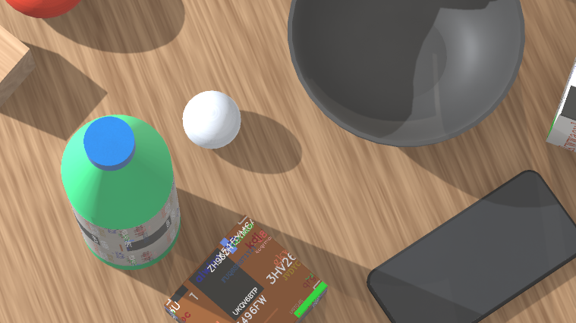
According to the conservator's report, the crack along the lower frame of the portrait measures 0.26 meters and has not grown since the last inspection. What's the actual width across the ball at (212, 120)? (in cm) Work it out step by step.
Distance ~ 147.5 cm
Opposite edges: (183, 119), (240, 119)
Size in the image = 240 - 183 = 57 px
Focal length ~ 2180 px
Physical size = distance * size in the image / focal length = 147.5 * 57 / 2180 = 3.9 cm
